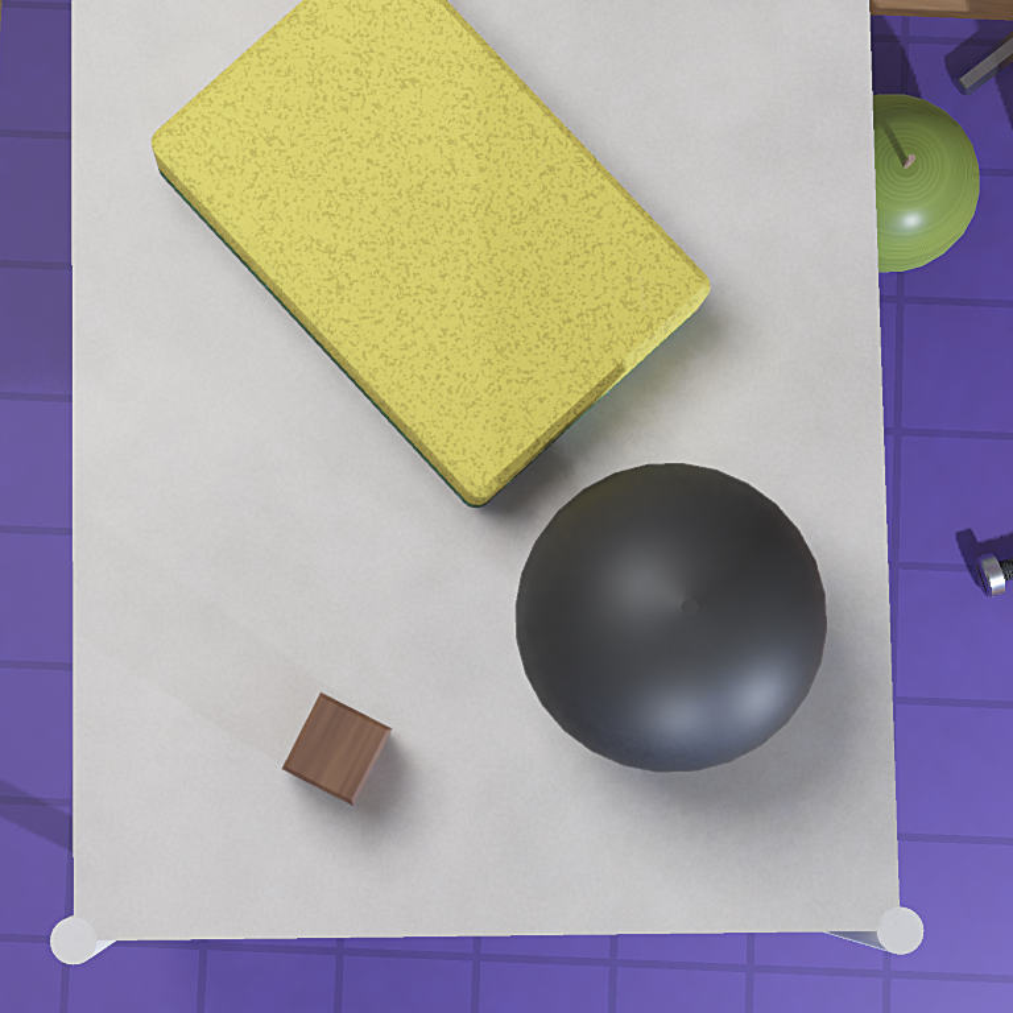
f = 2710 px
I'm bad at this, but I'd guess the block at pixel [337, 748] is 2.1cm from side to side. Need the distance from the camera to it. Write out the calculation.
Actual span ≈ 1.7 cm
Edge pixels: (300, 730), (372, 766)
Span in the image = √((372 − 300)² + (766 − 730)²) = 80 px
Distance = focal length × actual span / span in the image = 2710 × 1.7 / 80 = 57.6 cm
